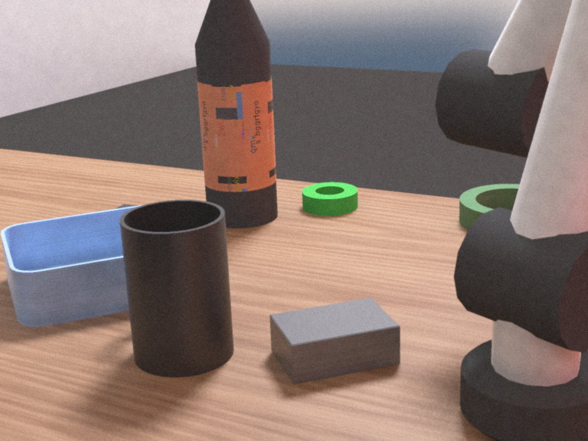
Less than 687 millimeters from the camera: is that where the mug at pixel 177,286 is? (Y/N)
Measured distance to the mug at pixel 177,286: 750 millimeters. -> N.
